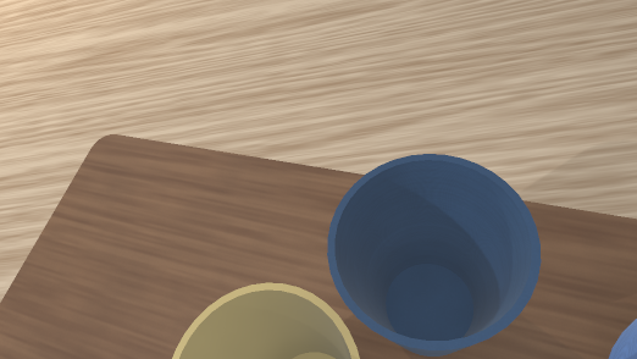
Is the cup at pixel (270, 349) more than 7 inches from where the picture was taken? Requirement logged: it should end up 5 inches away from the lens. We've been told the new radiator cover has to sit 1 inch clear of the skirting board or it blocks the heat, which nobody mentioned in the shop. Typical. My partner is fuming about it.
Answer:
yes
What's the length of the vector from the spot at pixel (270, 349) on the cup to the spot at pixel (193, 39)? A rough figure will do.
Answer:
It's about 12 inches.
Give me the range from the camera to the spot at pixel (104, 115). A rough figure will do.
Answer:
Around 15 inches.
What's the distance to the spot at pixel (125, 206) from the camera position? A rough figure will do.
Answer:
That's 13 inches.
